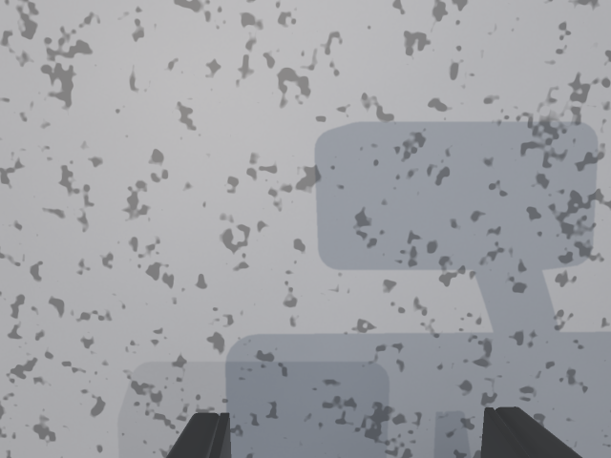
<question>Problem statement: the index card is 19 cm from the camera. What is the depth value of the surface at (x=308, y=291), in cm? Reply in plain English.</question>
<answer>Along the camera's viewing axis, the surface at (x=308, y=291) is 12.1 cm out.</answer>
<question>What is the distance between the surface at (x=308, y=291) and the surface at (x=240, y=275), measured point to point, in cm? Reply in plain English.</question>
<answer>The straight-line distance between the surface at (x=308, y=291) and the surface at (x=240, y=275) is 1.8 cm.</answer>
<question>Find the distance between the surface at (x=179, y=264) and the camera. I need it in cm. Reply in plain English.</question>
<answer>The camera depth at the surface at (x=179, y=264) is 12 cm.</answer>
